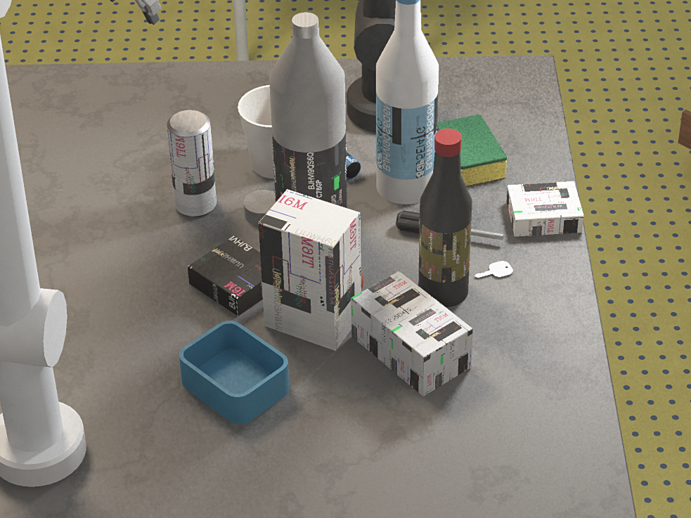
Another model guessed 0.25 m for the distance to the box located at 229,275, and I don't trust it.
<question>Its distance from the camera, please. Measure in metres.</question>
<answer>2.09 m</answer>
